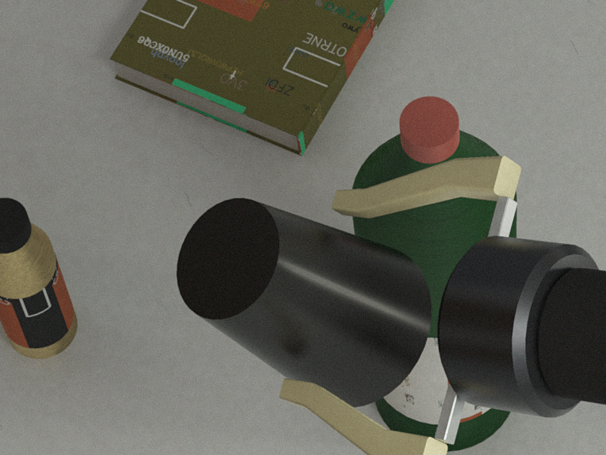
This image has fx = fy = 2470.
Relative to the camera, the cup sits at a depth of 1.11 m.
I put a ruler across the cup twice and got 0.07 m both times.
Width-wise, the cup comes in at 0.07 m.
